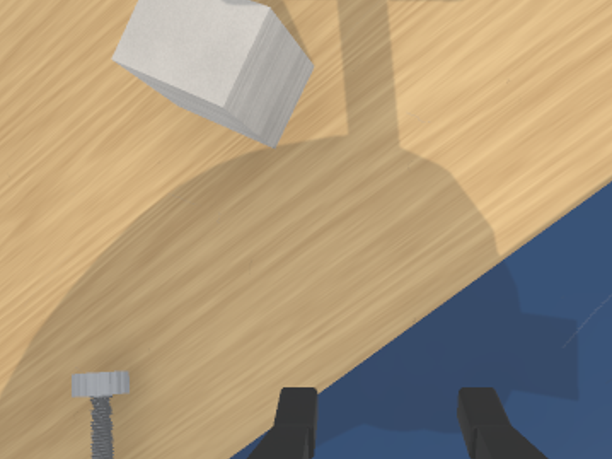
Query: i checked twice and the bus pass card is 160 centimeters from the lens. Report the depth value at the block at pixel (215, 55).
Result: ~19 centimeters
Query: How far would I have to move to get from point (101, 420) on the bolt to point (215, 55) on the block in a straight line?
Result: ~12.7 centimeters
